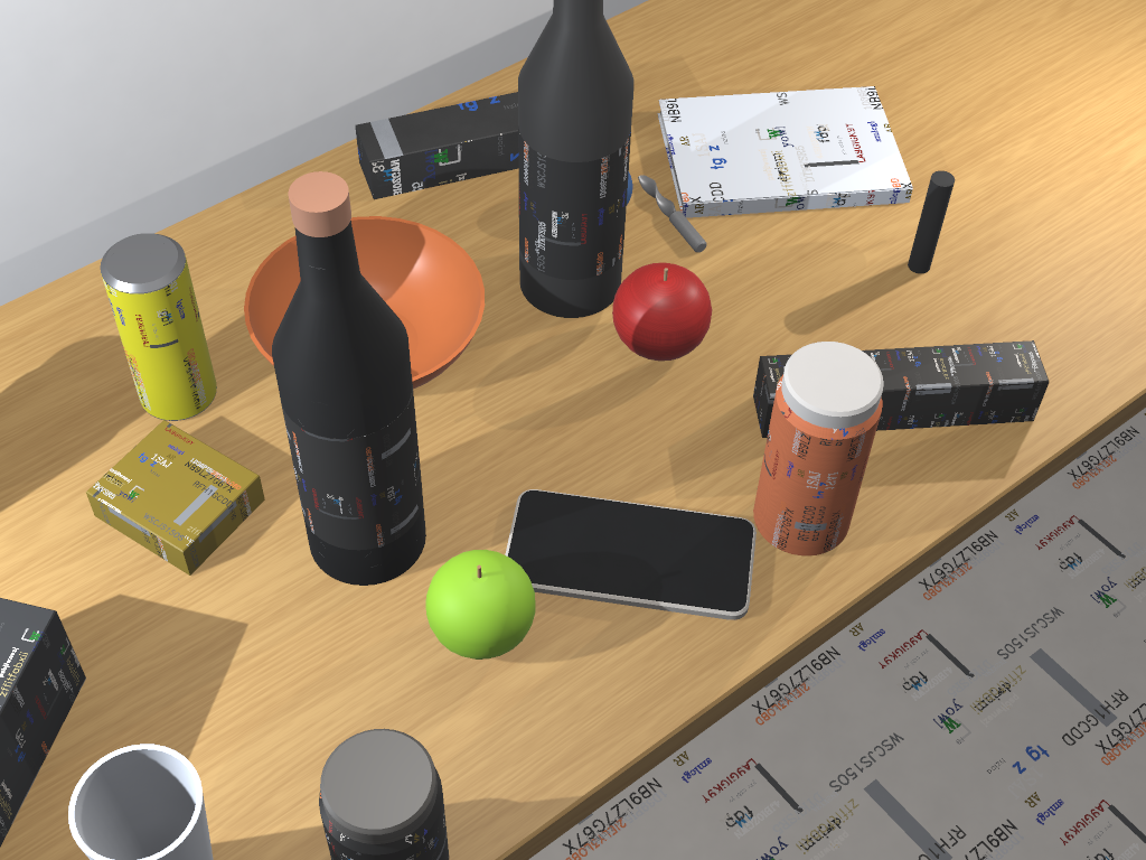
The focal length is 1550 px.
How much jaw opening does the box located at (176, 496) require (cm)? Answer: 8.8 centimeters
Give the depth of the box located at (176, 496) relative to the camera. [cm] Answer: 99.3 centimeters
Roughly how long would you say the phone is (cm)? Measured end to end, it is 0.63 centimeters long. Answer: Roughly 15.7 centimeters. The 0.63 centimeters figure must have the wrong number or unit.
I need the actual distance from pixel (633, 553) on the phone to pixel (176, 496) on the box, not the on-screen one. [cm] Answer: 29.5 centimeters
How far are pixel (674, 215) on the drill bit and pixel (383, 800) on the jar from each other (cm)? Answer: 57 centimeters
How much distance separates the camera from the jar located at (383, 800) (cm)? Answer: 77.5 centimeters
